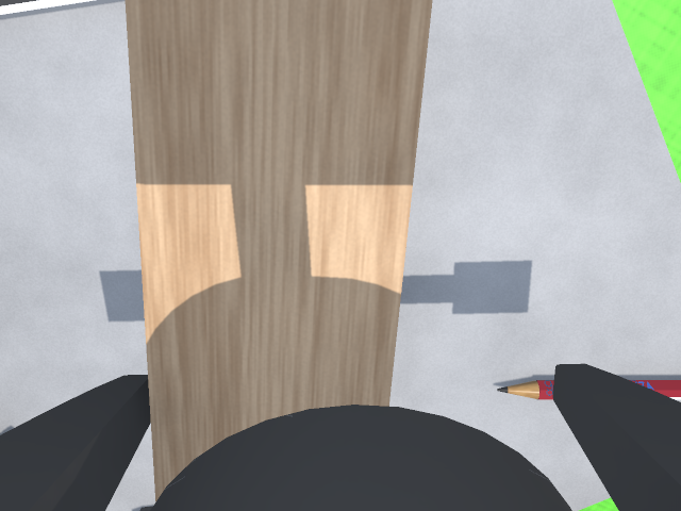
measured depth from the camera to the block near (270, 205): 10.1 centimeters.
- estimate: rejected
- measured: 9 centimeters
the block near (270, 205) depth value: 9 centimeters.
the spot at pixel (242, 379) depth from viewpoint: 10.1 centimeters.
